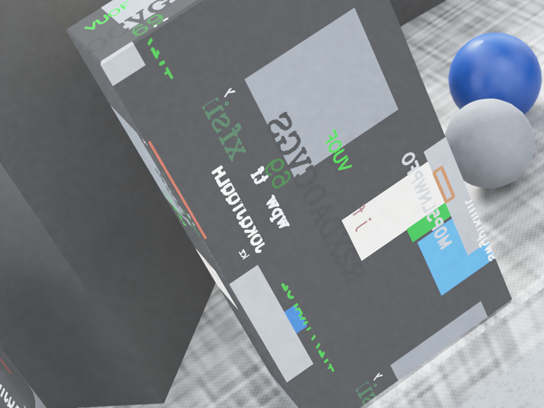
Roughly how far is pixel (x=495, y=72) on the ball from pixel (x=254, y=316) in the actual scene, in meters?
about 0.187 m

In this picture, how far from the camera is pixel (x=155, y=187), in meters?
about 0.555 m

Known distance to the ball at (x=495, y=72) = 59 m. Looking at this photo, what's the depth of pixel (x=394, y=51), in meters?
about 0.43 m

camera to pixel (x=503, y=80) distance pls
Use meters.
about 0.566 m

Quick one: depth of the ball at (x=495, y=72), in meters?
I think there's been a mix-up: it looks like 0.566 m, not 59 m.

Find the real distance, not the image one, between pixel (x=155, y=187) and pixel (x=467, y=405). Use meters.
about 1.07 m

